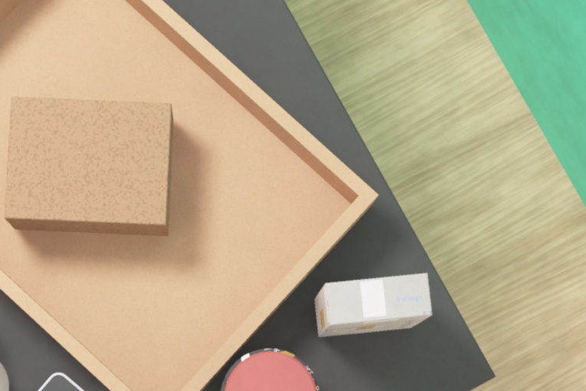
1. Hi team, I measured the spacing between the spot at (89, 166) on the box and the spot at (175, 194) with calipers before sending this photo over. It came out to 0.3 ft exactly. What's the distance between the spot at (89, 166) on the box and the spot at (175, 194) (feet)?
0.3 ft.
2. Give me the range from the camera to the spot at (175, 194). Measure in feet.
4.4 ft.
